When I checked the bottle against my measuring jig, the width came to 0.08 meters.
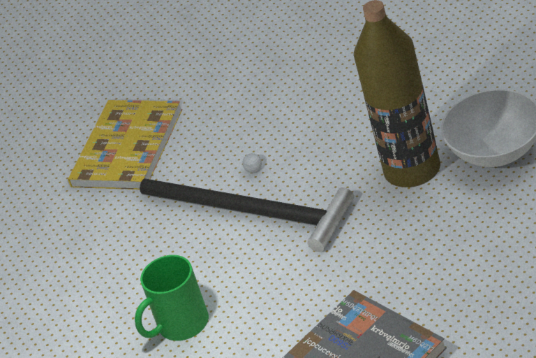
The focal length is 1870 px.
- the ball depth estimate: 2.71 meters.
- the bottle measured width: 0.08 meters.
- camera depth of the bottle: 2.53 meters.
